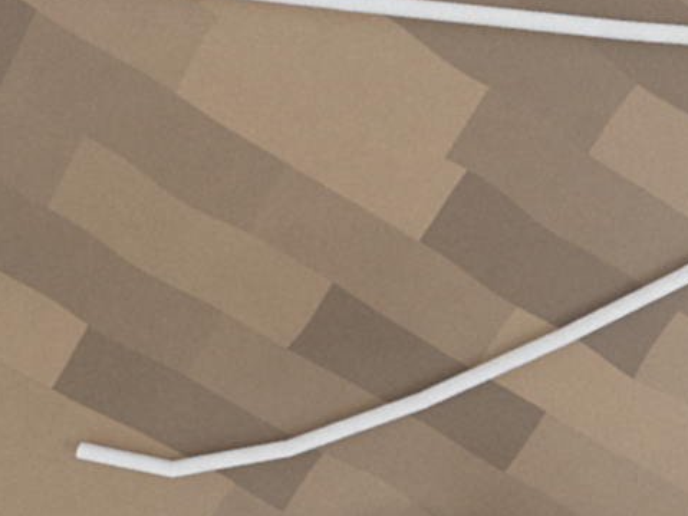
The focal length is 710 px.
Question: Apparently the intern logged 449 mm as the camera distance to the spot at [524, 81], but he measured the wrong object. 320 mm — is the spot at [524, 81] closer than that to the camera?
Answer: yes

